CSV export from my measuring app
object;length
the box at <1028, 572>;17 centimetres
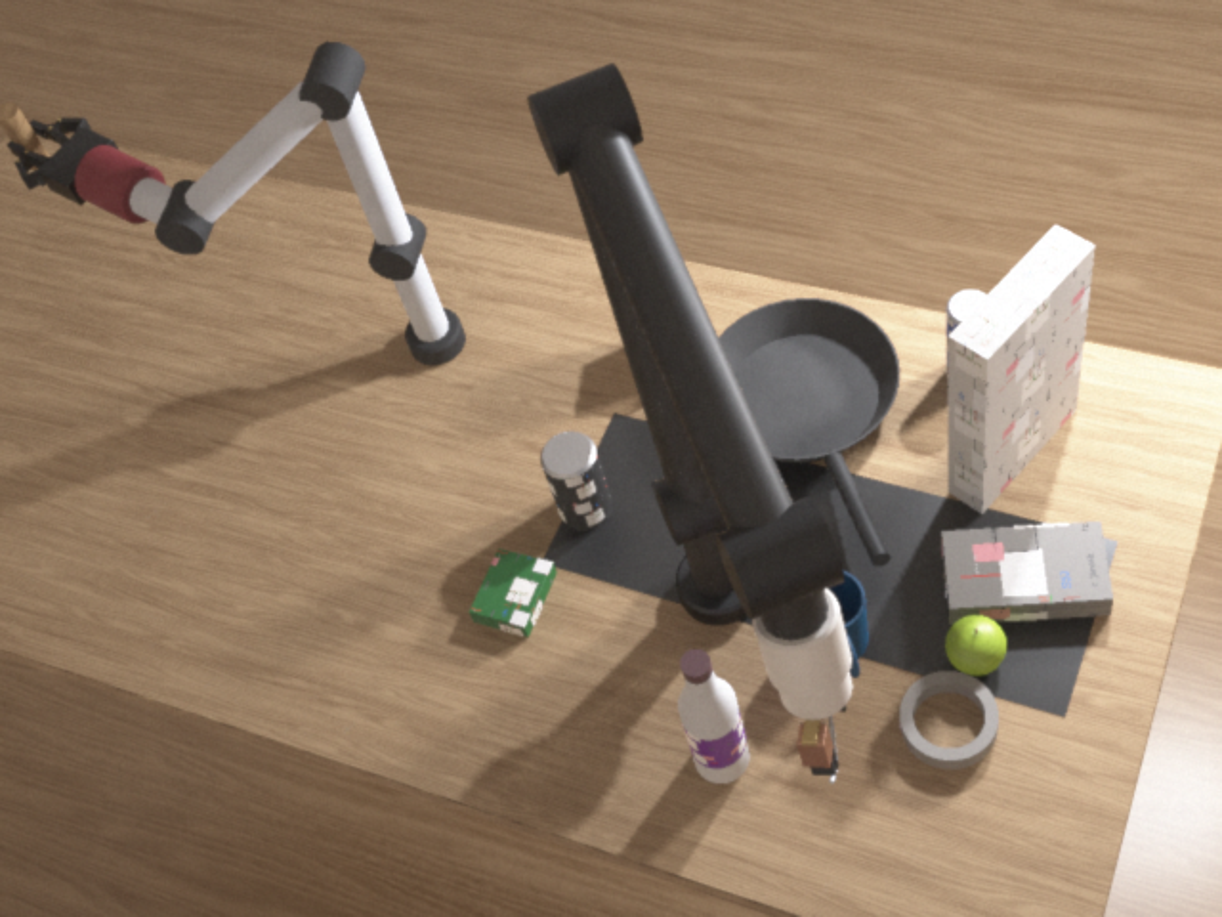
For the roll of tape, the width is 10 centimetres.
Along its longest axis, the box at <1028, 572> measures 17 centimetres.
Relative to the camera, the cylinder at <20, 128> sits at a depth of 193 centimetres.
